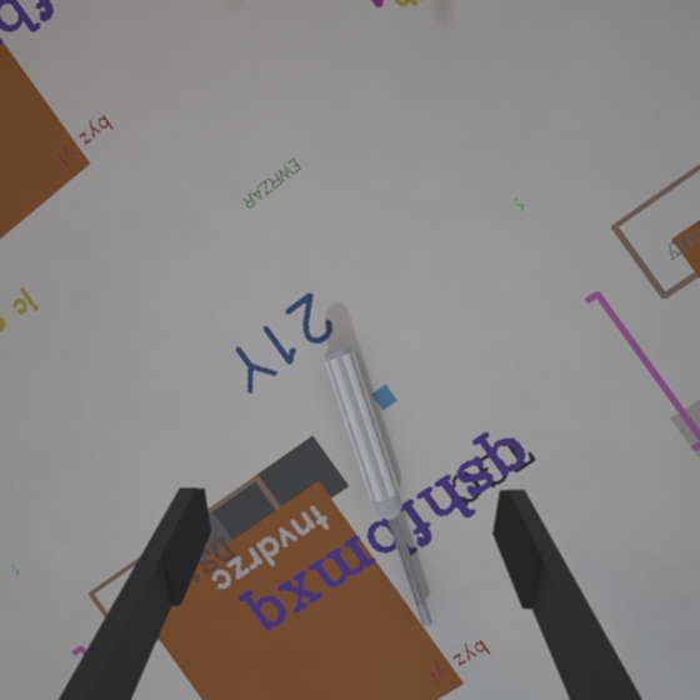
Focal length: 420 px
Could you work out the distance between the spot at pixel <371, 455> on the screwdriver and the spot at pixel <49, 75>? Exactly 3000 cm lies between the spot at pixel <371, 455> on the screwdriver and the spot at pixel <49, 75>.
That 3000 cm doesn't fit this picture. I'd estimate 22.4 cm.

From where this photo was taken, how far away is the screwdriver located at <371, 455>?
Estimated at 17.6 cm.

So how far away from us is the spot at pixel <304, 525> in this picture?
Somewhere near 19.3 cm.

